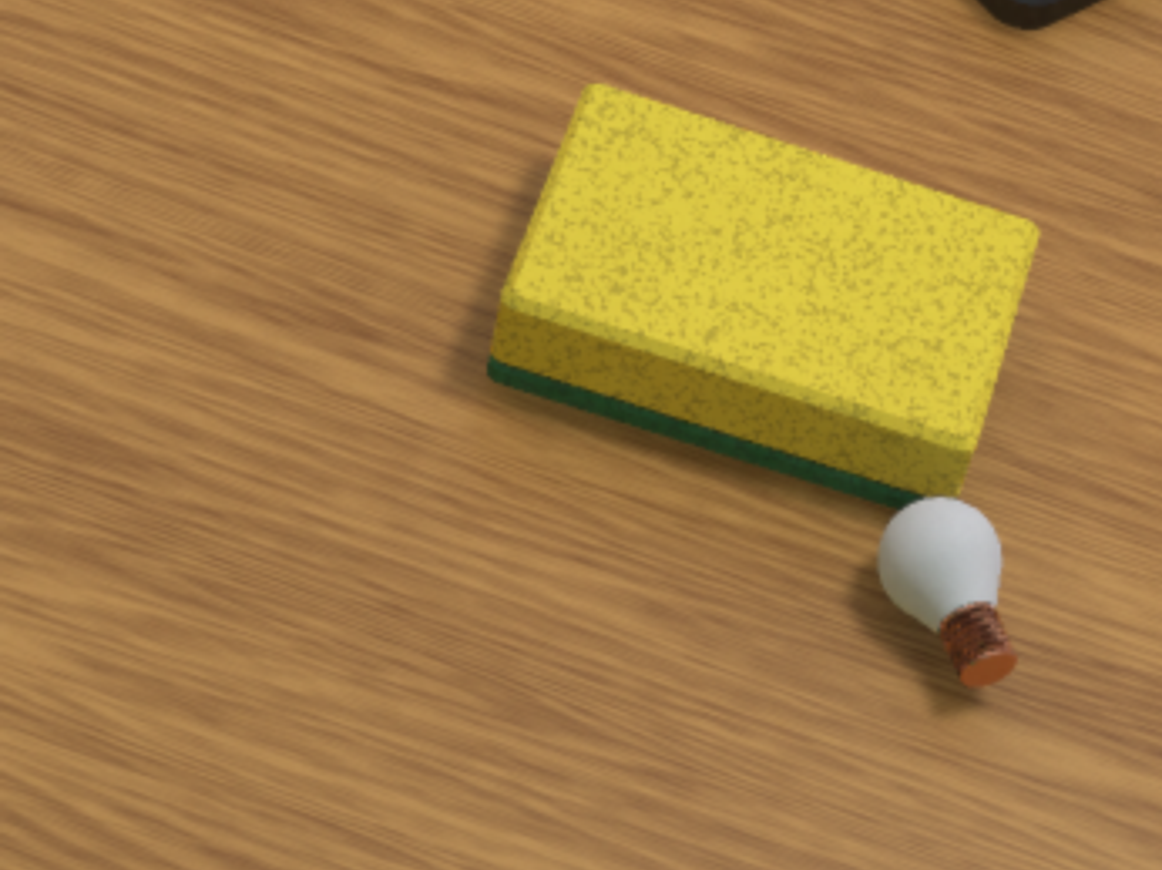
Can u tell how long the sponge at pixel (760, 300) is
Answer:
approximately 9.5 cm
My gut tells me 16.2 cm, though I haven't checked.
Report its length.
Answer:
approximately 9.5 cm
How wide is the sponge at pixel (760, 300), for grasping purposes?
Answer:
approximately 6.5 cm
